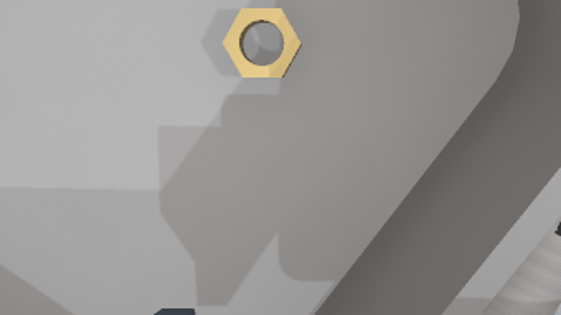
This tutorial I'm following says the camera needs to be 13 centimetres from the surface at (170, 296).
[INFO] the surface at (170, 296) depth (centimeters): 14.8
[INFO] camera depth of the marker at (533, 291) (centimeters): 13.1
